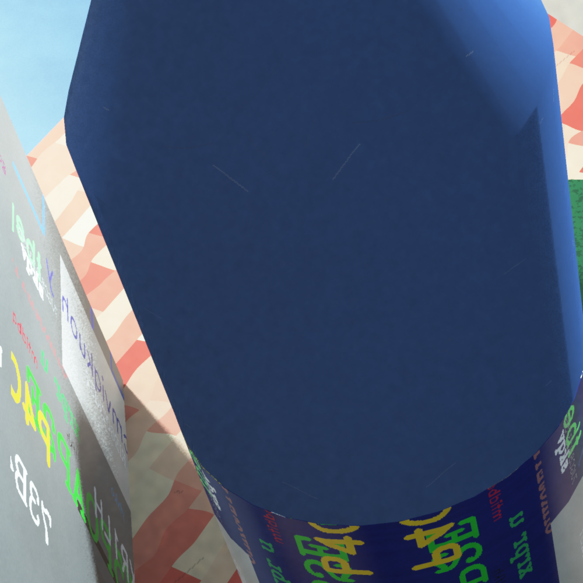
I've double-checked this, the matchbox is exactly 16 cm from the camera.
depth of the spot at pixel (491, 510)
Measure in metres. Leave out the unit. 0.316
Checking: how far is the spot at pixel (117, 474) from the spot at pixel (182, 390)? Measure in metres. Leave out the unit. 0.217
